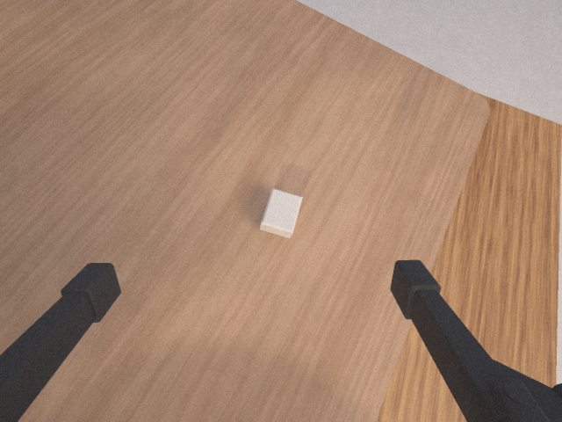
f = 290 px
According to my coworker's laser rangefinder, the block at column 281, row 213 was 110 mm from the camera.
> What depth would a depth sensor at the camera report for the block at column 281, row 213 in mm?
110 mm
